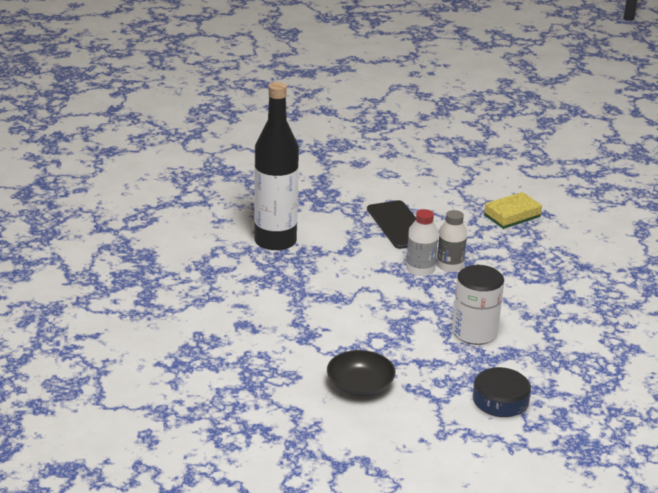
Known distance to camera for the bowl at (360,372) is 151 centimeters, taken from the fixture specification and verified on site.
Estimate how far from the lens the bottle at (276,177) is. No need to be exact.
167 centimeters.
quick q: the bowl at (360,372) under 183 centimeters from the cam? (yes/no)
Yes.
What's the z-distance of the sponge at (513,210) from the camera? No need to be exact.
180 centimeters.
